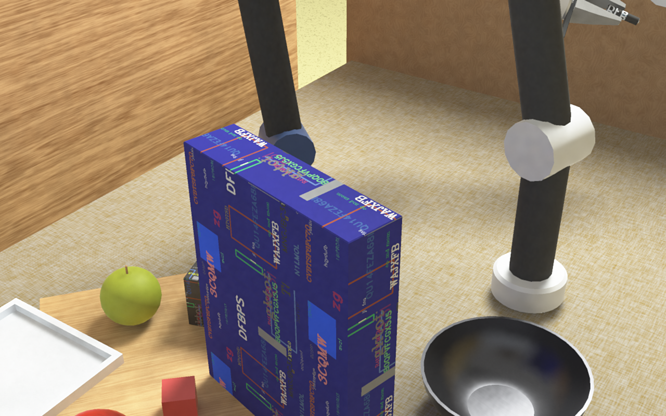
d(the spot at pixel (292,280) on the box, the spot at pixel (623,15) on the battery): 67.3 centimeters.
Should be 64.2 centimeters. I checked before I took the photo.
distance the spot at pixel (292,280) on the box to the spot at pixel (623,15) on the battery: 64.2 centimeters.
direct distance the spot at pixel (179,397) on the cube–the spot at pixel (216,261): 13.6 centimeters.
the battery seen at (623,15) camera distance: 102.9 centimeters.
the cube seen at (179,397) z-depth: 74.2 centimeters.
